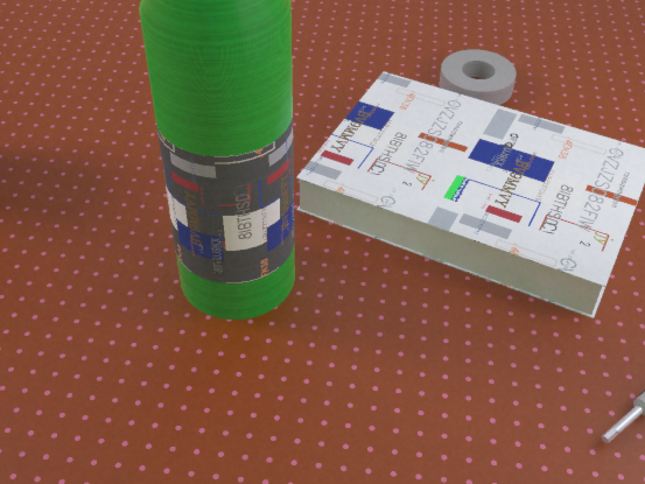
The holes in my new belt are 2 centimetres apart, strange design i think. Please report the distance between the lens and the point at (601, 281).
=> 61.4 centimetres
